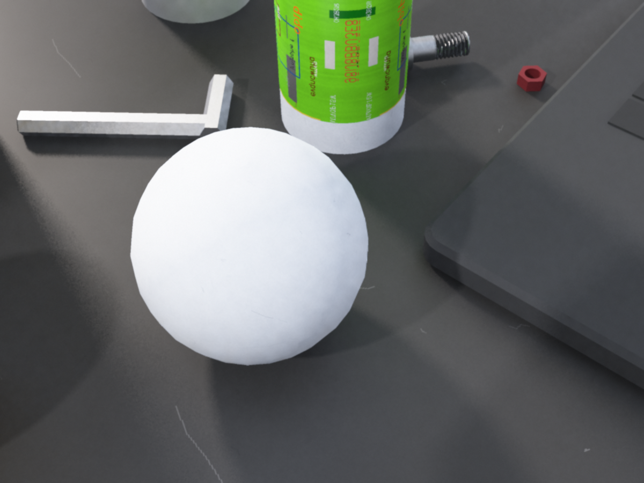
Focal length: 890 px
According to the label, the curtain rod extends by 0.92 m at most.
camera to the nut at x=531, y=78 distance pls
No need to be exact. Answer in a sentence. In camera coordinates, the nut at x=531, y=78 has a depth of 0.34 m.
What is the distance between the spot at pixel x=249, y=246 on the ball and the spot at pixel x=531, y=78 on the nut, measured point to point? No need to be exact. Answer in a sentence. The Euclidean distance from the spot at pixel x=249, y=246 on the ball to the spot at pixel x=531, y=78 on the nut measures 0.17 m.
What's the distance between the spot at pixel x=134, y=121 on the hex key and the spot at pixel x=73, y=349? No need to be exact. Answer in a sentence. Taking depth into account, the spot at pixel x=134, y=121 on the hex key and the spot at pixel x=73, y=349 are 0.09 m apart.
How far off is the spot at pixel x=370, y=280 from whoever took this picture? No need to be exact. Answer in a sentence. The camera sees the spot at pixel x=370, y=280 at a depth of 0.29 m.
